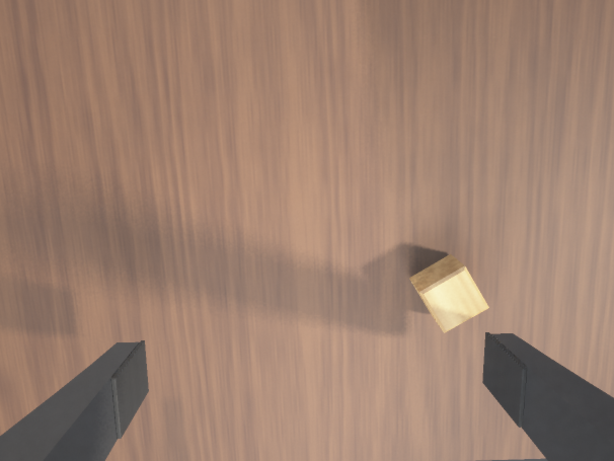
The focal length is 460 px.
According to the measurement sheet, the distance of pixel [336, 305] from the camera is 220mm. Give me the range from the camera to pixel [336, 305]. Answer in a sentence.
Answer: The depth of pixel [336, 305] is 220mm.
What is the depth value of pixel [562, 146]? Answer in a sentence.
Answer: The z-distance from the camera to pixel [562, 146] is 204mm.
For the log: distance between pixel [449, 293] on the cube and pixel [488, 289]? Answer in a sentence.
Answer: The straight-line distance between pixel [449, 293] on the cube and pixel [488, 289] is 35mm.
